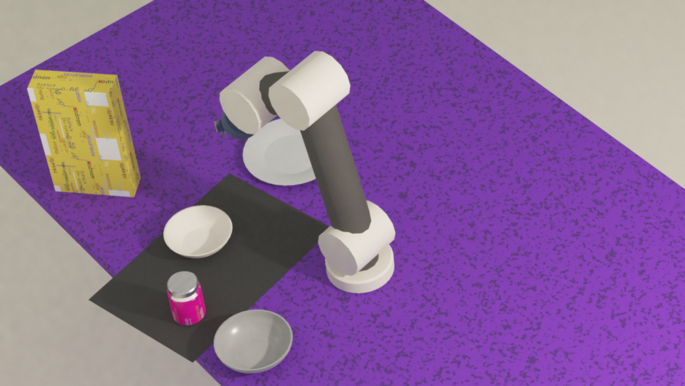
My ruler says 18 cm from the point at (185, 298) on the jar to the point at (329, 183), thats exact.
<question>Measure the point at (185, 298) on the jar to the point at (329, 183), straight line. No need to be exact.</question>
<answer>18 cm.</answer>
